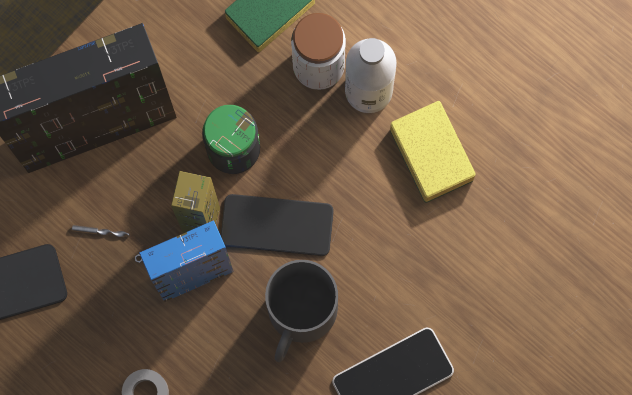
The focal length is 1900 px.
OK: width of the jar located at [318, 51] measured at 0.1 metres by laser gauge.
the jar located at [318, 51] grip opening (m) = 0.1
